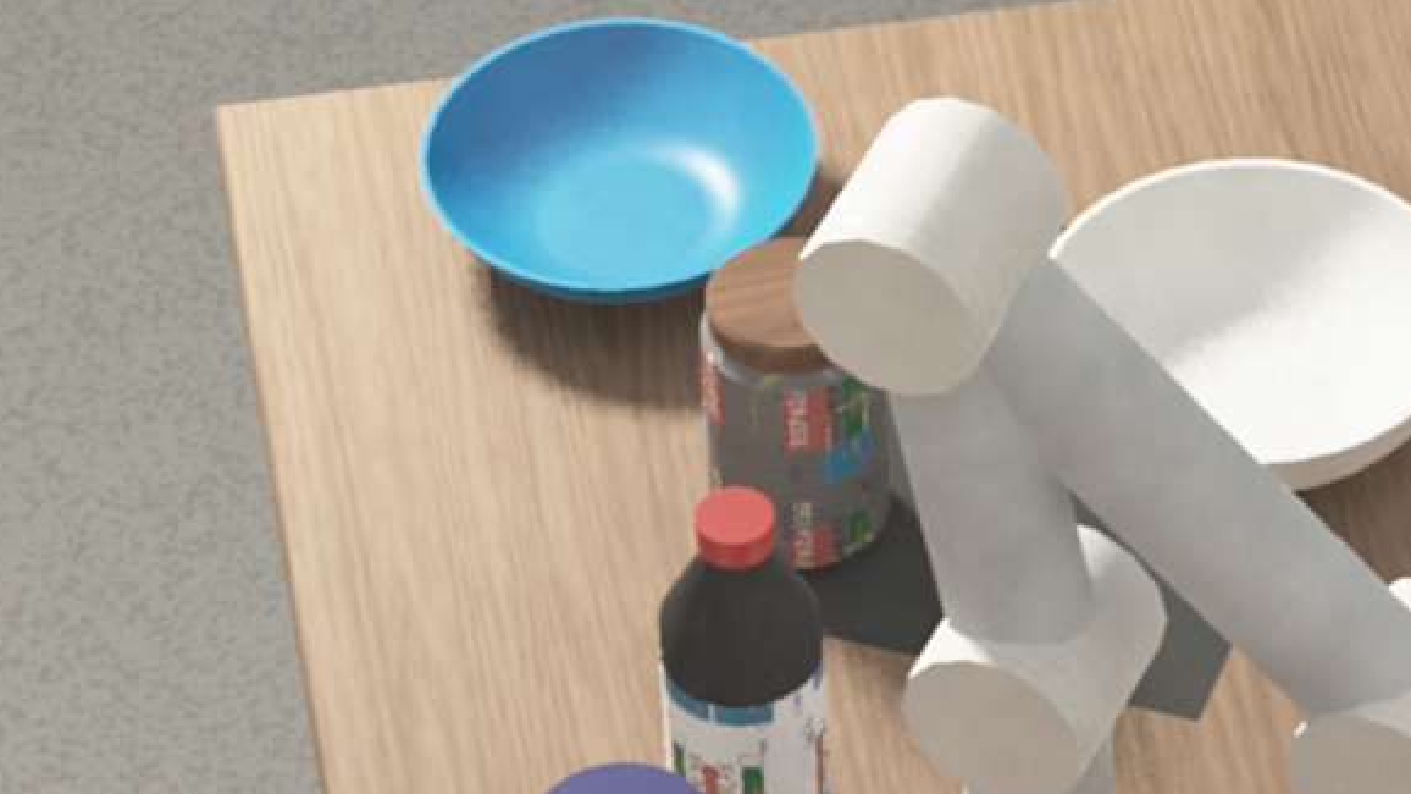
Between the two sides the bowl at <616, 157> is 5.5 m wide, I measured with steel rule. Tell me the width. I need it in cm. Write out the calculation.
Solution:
5.5 m can't be right, so I'll go by the picture.
Depth ≈ 416.8 cm
Endpoints: (421, 160), (814, 160)
Apparent span = 814 - 421 = 393 px
Focal length ≈ 10140 px
Physical span = depth · apparent span / focal length = 416.8 · 393 / 10140 = 16.2 cm
